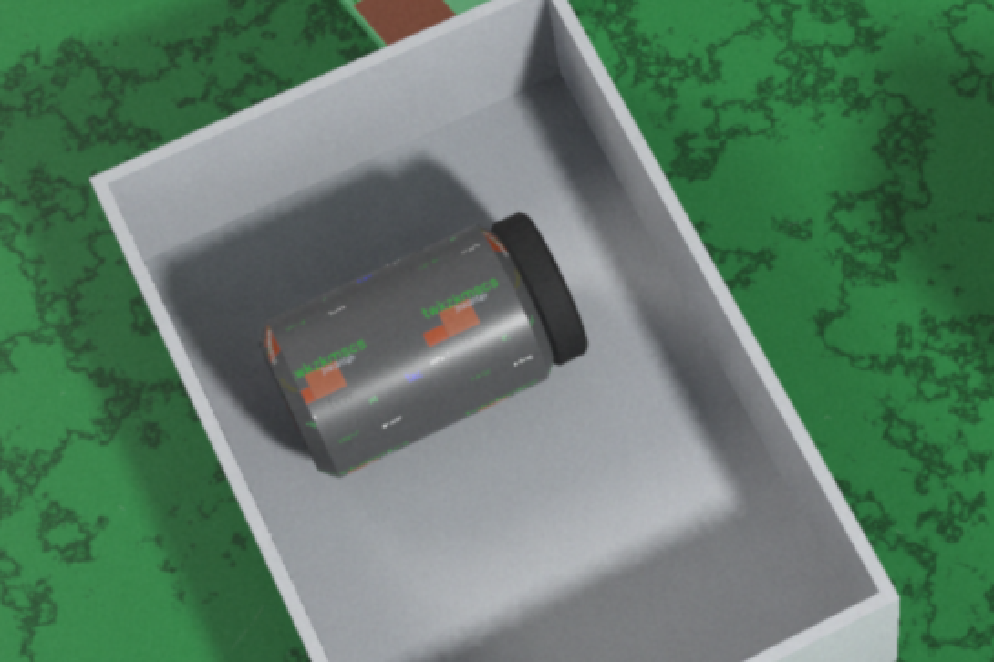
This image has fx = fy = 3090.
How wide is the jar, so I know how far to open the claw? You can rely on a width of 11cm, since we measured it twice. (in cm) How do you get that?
Physical size ≈ 11.0 cm (given)
Answer: 11.0 cm
